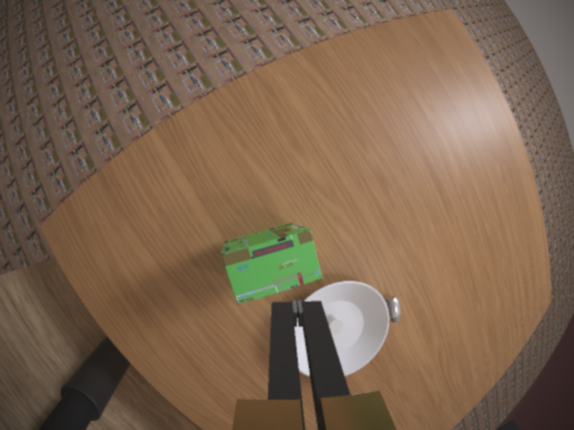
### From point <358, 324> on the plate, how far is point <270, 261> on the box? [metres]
They're about 0.221 m apart.

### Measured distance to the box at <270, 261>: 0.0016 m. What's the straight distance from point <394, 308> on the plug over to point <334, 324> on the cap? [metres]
Roughly 0.105 m.

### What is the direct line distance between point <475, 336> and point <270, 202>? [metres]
0.569 m or so.

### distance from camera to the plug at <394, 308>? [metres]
I'd say 0.374 m.

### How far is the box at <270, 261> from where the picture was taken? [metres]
About 0.255 m, going by the photo. Is 0.0016 m a typo?

